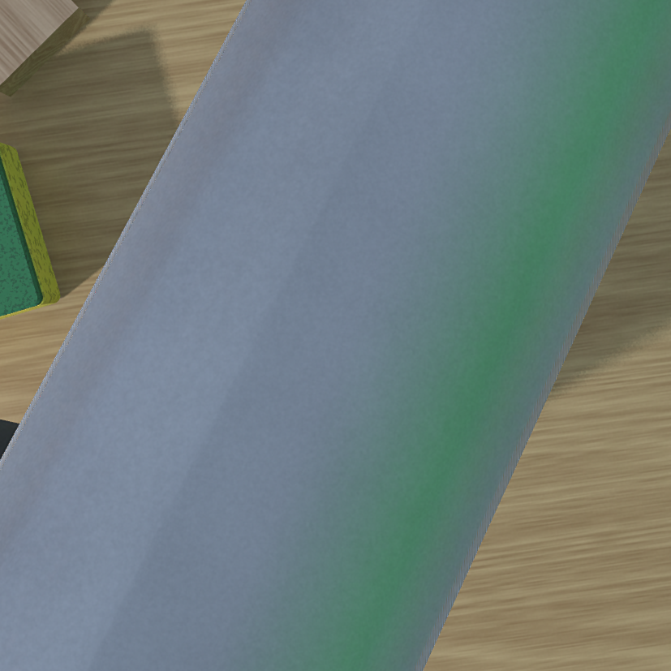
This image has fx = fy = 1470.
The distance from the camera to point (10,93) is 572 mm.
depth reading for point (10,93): 572 mm
